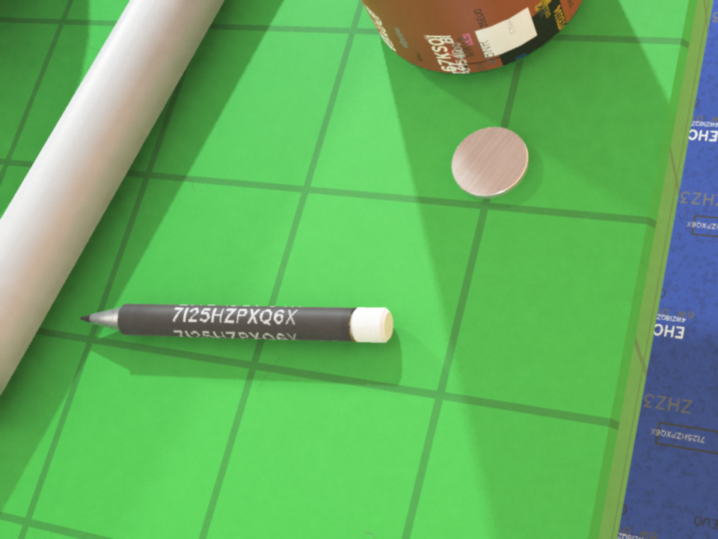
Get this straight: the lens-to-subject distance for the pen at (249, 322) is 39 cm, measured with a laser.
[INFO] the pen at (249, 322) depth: 39 cm.
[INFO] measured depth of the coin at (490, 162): 39.4 cm.
